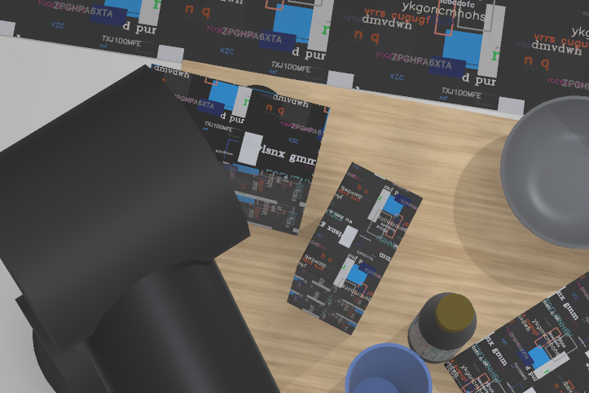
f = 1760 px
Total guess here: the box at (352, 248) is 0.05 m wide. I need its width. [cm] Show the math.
Distance from the camera: about 138.7 cm
Opposite edges: (316, 230), (387, 267)
Span in pixels = sqrt((387 - 316)^2 + (267 - 230)^2) = 80 px
True span = distance from the camera * span in pixels / focal length = 138.7 * 80 / 1760 = 6.3 cm
